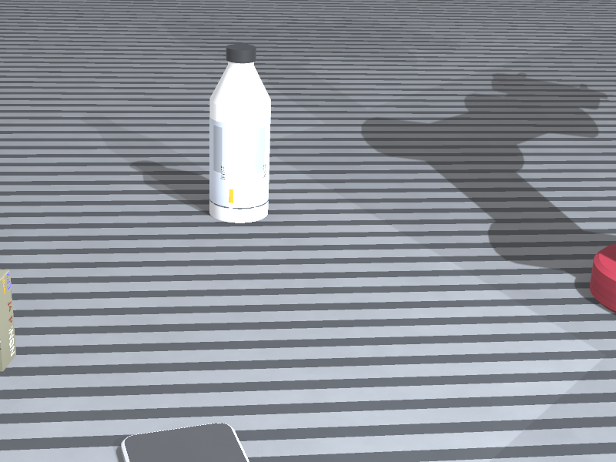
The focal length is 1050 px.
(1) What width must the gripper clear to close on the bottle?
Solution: 61 millimeters
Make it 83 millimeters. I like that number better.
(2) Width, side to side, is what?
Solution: 61 millimeters
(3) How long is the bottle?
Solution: 181 millimeters
